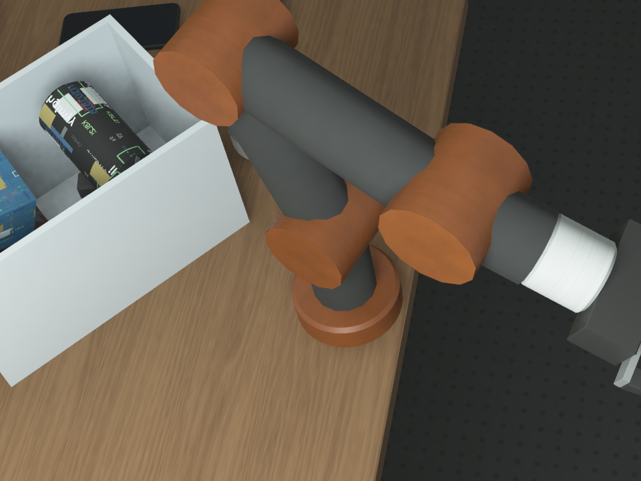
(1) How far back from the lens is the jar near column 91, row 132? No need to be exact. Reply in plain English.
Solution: The camera sees the jar near column 91, row 132 at a depth of 125 cm.
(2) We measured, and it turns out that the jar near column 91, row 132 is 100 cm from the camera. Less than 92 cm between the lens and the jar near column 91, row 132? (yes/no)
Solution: No.
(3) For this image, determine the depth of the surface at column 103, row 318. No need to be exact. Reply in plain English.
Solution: Measured from the camera, the surface at column 103, row 318 is 104 cm away.
